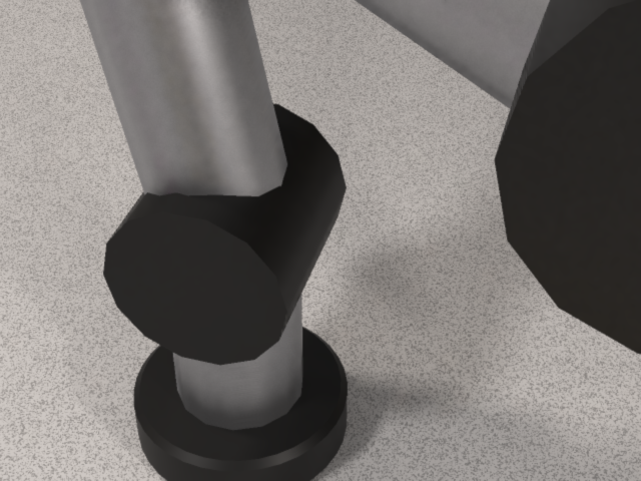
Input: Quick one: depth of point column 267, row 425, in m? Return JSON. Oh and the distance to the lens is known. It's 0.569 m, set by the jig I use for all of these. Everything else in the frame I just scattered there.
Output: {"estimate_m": 0.569}
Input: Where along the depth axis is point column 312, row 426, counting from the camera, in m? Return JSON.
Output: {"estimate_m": 0.568}
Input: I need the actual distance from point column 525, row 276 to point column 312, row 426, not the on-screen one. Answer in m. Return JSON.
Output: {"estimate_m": 0.208}
